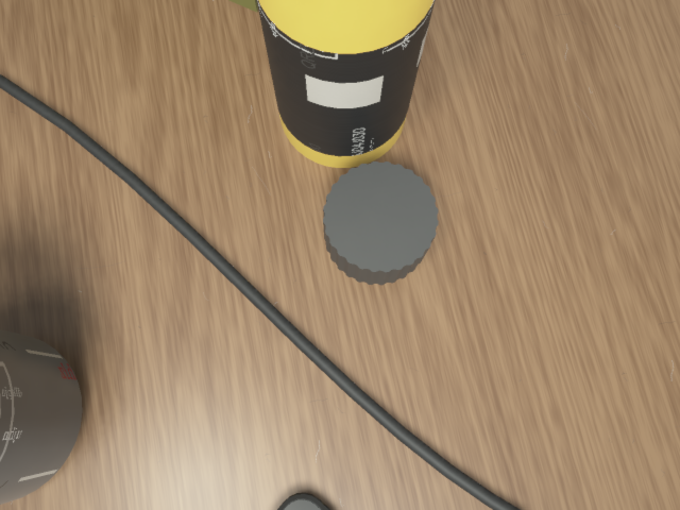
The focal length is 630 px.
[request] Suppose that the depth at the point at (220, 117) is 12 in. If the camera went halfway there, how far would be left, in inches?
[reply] 6
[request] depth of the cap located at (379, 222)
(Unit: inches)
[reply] 10.4
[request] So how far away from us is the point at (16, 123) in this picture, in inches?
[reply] 11.9
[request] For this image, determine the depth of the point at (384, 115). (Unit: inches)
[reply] 10
